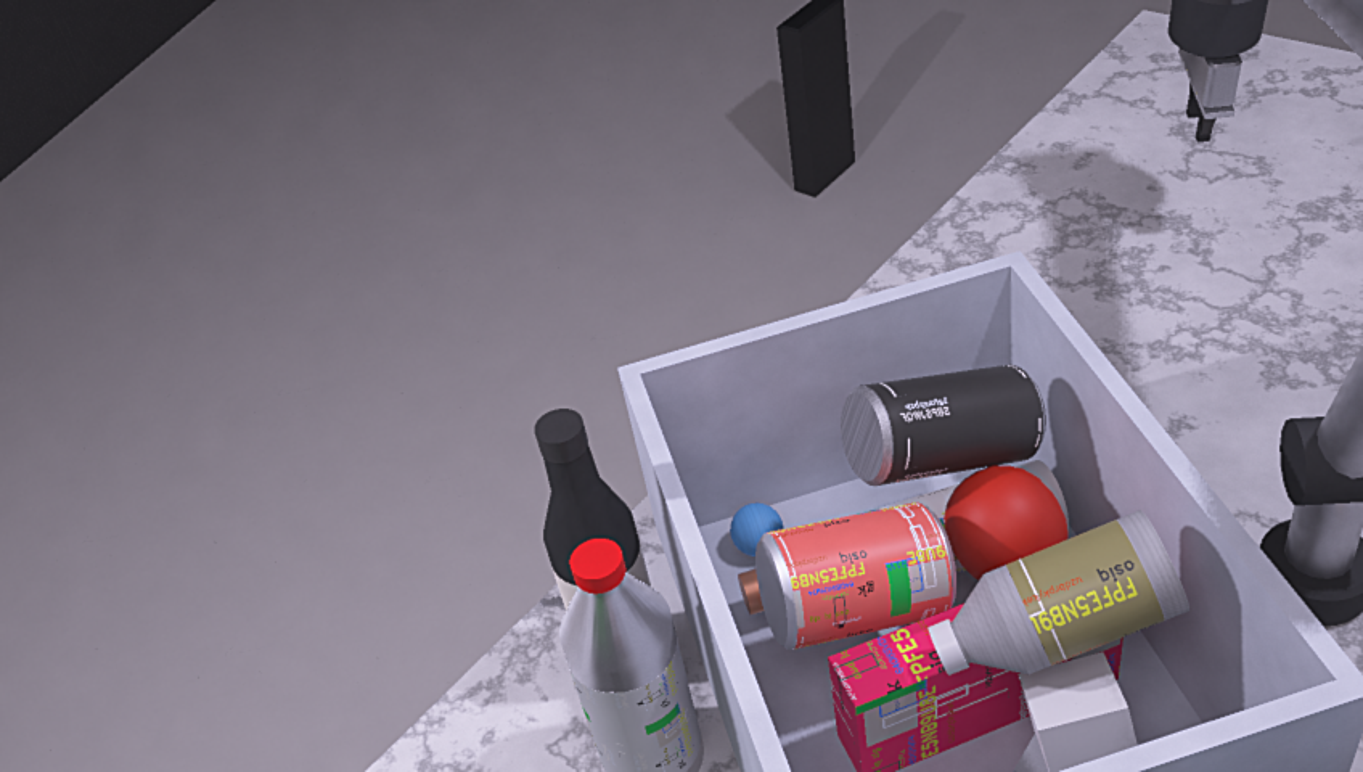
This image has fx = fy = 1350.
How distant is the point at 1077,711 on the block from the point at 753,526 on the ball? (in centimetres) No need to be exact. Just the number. 29
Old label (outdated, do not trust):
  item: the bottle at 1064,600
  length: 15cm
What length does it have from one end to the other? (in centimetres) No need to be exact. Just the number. 14
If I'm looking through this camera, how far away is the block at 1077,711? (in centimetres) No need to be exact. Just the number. 77
